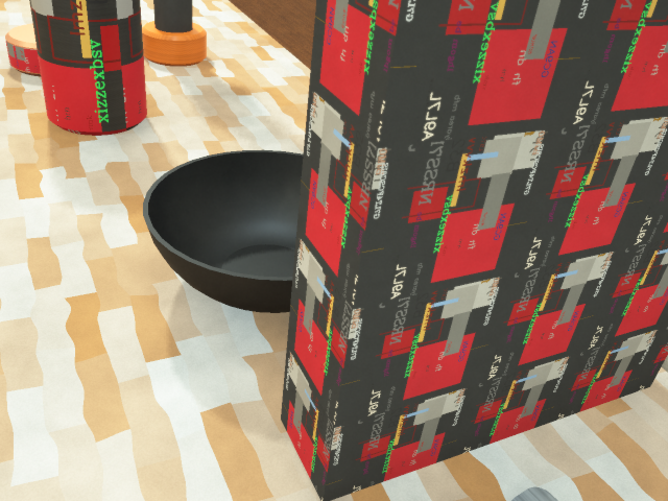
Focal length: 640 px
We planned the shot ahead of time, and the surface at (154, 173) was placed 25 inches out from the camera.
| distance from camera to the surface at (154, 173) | 25 inches |
